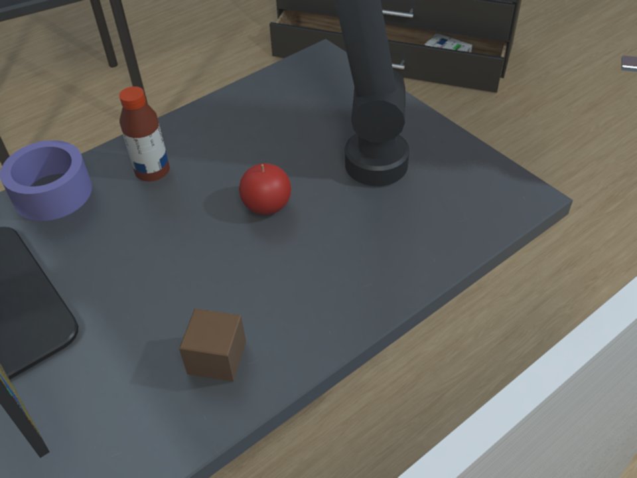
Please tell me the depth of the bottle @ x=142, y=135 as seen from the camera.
Its depth is about 88.1cm.
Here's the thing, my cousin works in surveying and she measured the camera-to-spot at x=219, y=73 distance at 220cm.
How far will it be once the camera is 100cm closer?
That comes to 120cm.
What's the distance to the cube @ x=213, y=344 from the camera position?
71.3cm from the camera.
